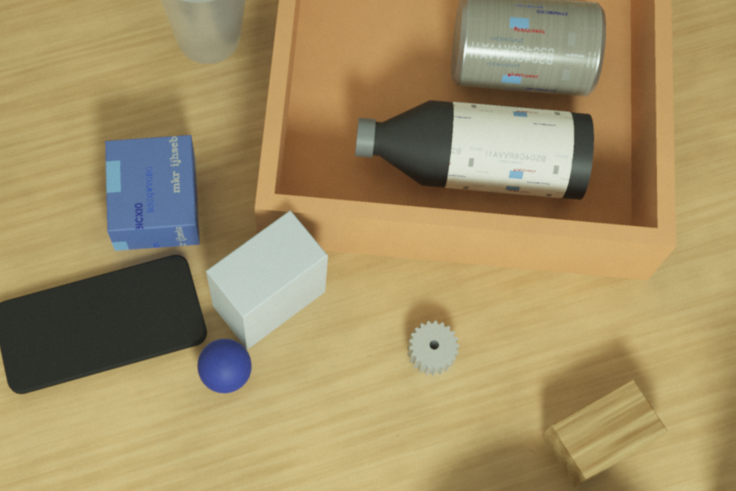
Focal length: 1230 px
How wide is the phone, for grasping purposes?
Roughly 2.9 inches.
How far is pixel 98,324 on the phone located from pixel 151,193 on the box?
Roughly 4.2 inches.
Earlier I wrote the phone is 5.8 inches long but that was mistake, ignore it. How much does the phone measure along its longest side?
Roughly 5.9 inches.
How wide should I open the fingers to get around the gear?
Roughly 1.4 inches.
